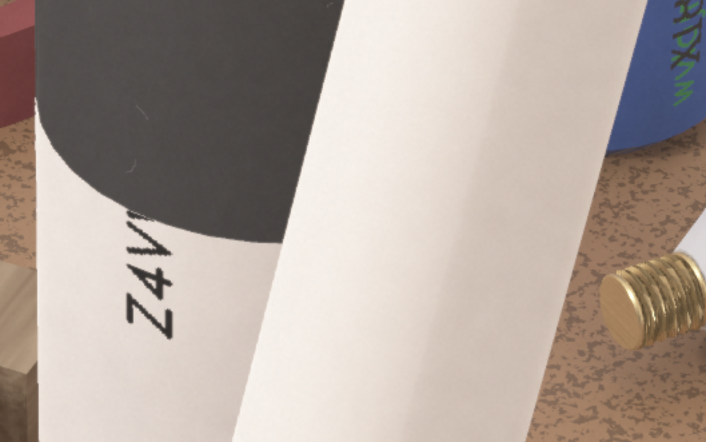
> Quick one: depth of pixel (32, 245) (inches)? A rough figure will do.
55
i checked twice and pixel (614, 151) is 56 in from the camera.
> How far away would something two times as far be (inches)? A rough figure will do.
112
